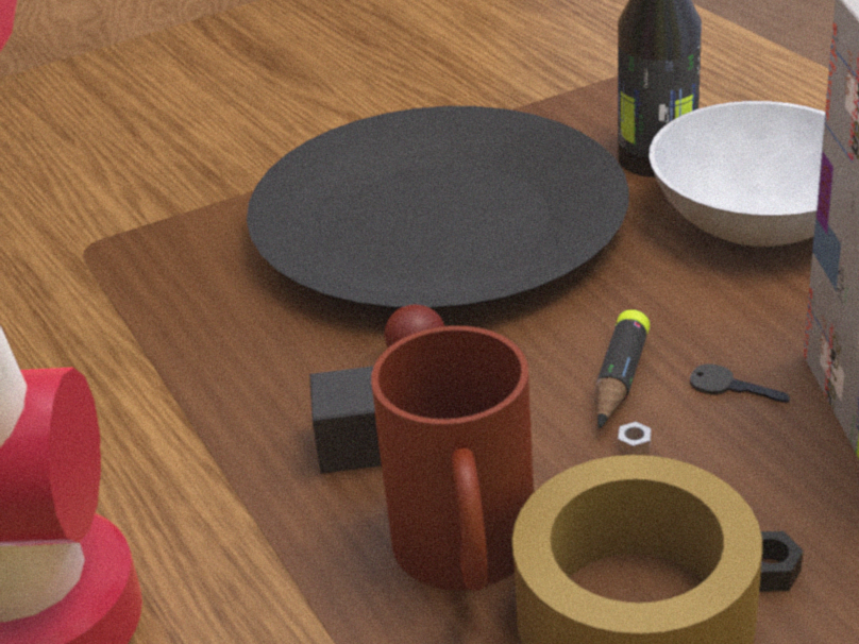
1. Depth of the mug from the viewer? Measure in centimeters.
63.5 cm.
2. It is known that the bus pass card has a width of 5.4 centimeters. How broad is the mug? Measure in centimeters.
6.8 cm.
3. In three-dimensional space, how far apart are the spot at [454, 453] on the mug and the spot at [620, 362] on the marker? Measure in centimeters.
18 cm.
